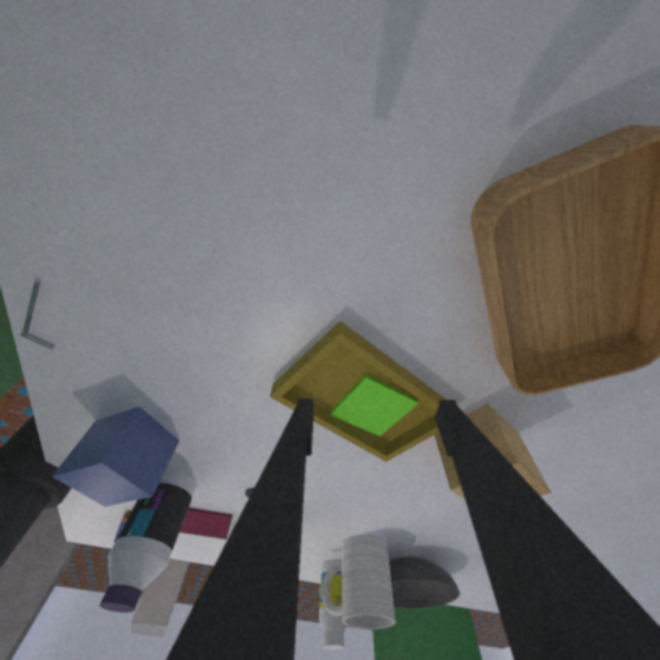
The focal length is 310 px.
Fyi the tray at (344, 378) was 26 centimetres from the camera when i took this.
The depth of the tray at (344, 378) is 26 centimetres.
